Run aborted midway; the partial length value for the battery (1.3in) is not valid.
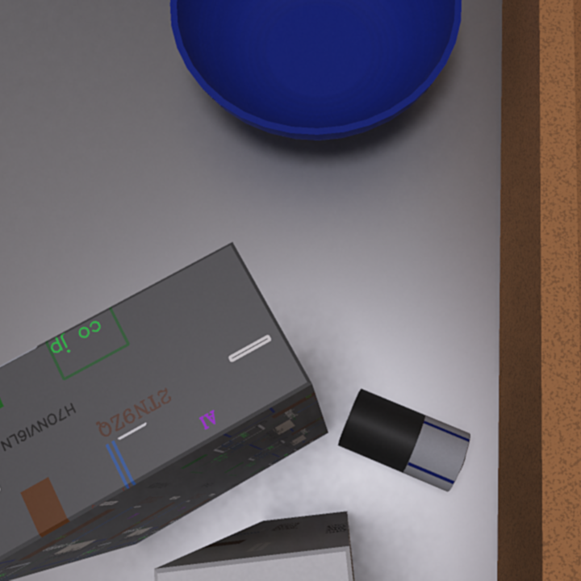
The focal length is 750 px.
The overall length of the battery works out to 2in.
